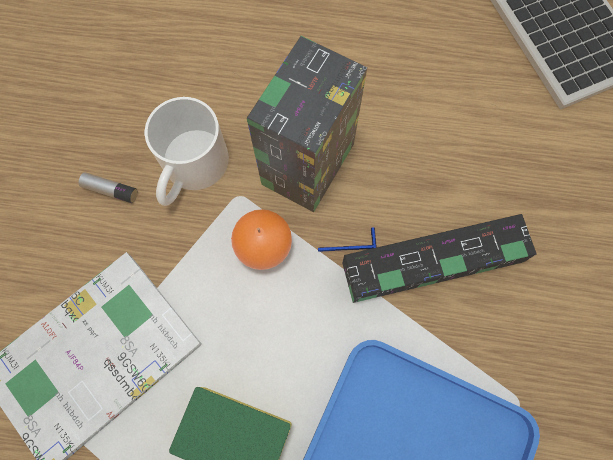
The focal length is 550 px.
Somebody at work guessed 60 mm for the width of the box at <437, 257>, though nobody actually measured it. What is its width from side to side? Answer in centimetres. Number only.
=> 5
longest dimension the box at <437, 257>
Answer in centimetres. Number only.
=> 20.3
